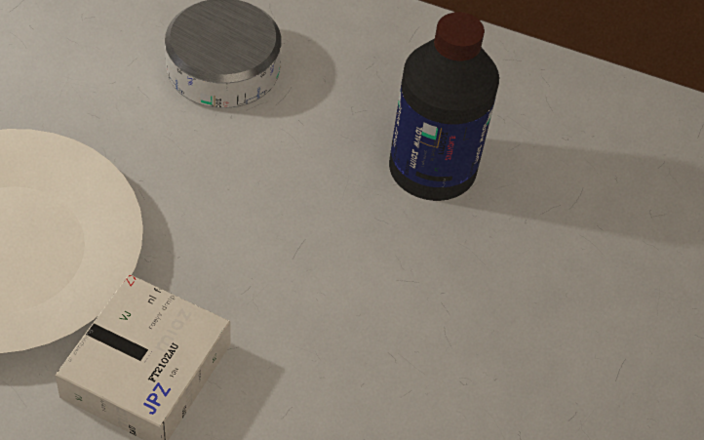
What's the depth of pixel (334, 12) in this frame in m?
1.035m
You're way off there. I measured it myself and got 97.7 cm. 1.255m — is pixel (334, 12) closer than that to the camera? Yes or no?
yes
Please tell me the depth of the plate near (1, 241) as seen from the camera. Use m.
0.826m
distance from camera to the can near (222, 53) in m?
0.898m
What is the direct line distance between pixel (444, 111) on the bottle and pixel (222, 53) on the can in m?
0.175m
